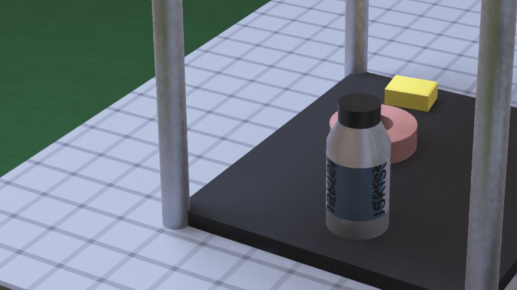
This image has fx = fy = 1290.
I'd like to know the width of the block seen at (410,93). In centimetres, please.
2.8
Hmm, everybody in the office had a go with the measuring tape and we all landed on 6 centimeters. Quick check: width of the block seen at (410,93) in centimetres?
6
